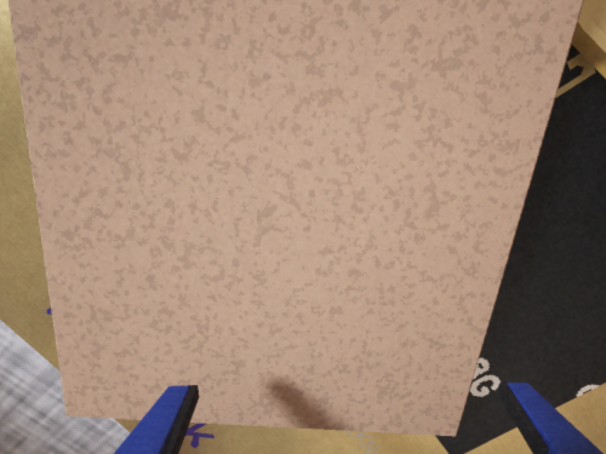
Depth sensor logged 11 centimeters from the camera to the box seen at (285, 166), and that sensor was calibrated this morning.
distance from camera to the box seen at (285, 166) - 11 centimeters.
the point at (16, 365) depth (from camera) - 16.9 centimeters.
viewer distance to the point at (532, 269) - 15.1 centimeters.
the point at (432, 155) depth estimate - 10.8 centimeters.
